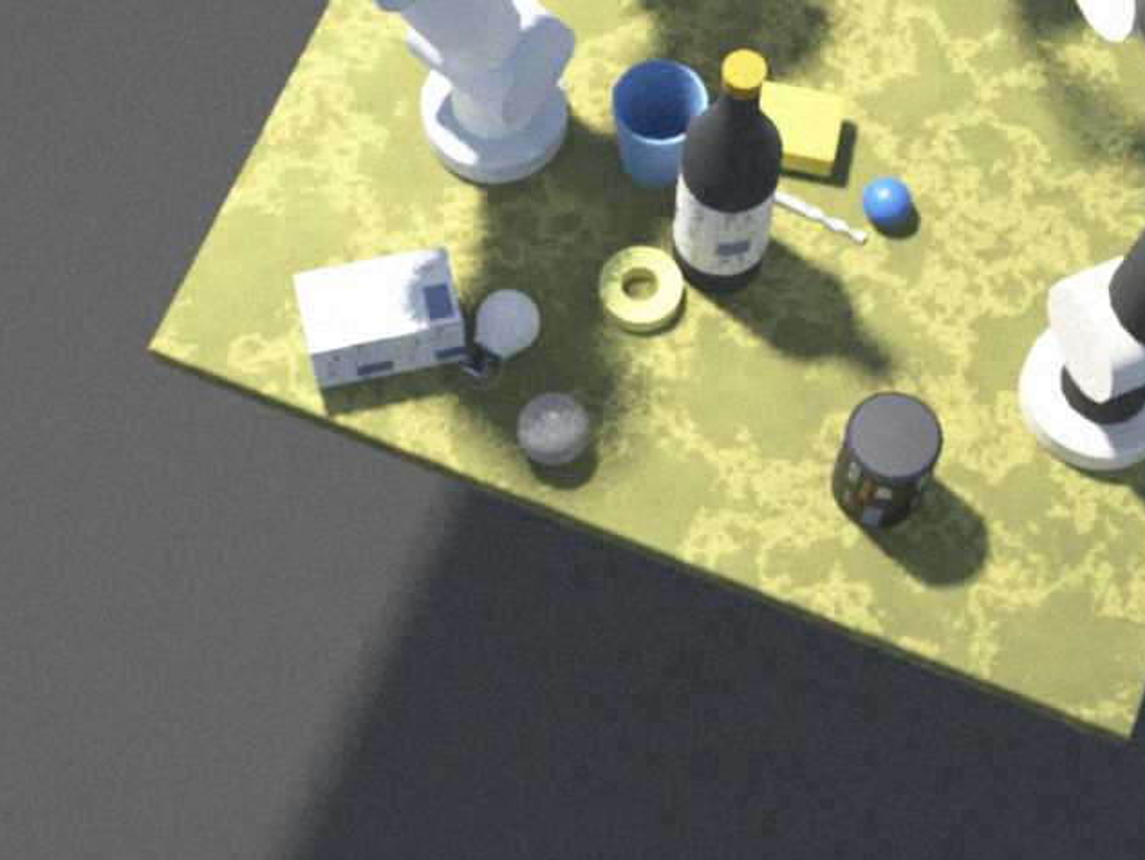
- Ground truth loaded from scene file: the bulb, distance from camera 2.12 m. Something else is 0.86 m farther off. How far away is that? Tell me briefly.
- Going by the figure you gave, it's 2.98 m.
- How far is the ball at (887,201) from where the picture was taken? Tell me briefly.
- It's 2.17 m away.
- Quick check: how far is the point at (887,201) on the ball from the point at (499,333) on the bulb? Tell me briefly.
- Straight line: 0.37 m.
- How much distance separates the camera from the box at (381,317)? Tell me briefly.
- It's 2.09 m away.
